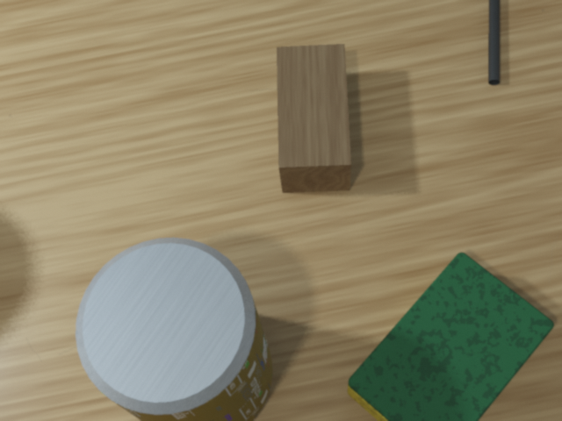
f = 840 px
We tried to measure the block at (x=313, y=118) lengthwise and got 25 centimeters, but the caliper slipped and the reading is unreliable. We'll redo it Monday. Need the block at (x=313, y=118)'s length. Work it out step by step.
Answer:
Distance from the camera ≈ 47.2 cm
Opposite edges: (310, 46), (315, 191)
Apparent size = √((315 − 310)² + (191 − 46)²) = 145 px
Actual size = distance from the camera × apparent size ÷ focal length = 47.2 × 145 ÷ 840 = 8.1 cm
